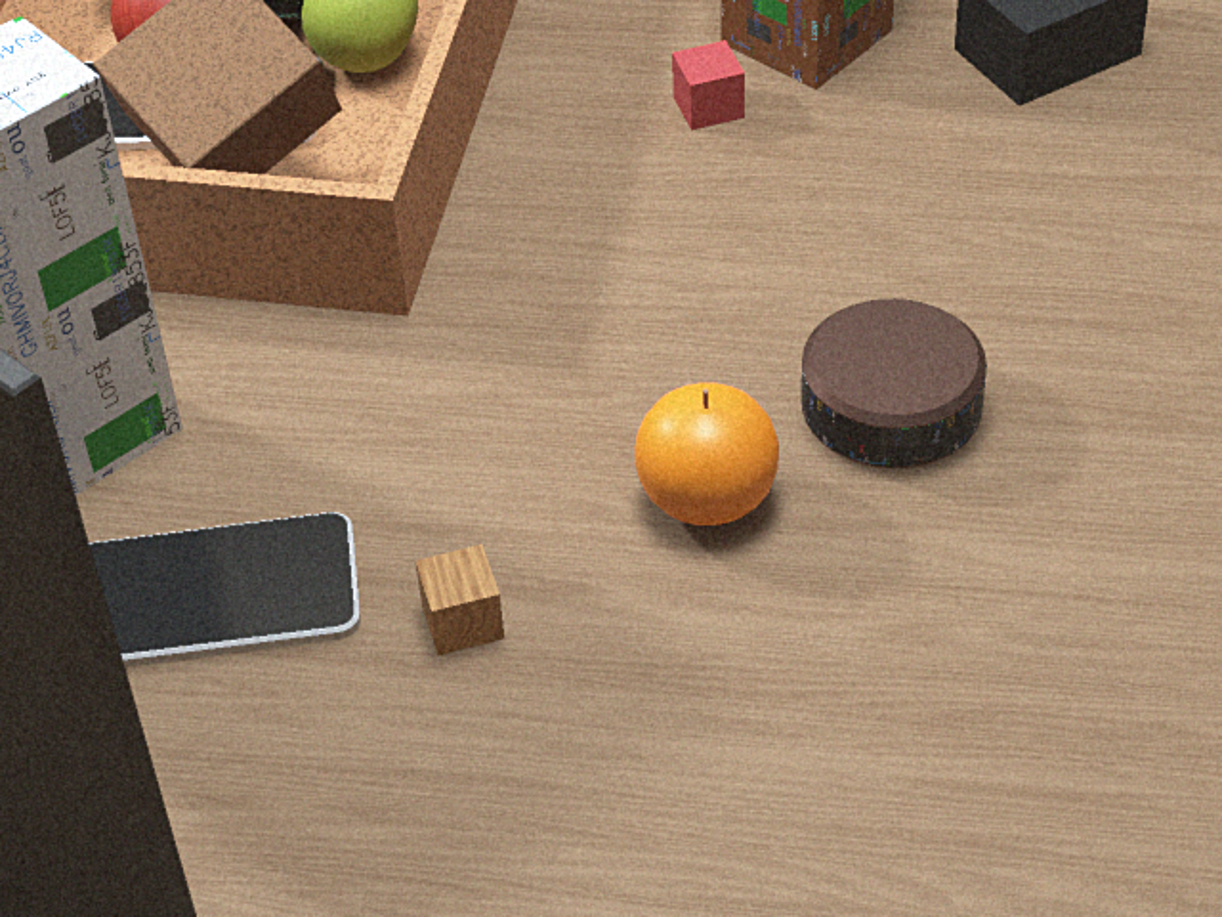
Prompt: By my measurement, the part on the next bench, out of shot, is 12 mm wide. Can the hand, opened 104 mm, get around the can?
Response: yes

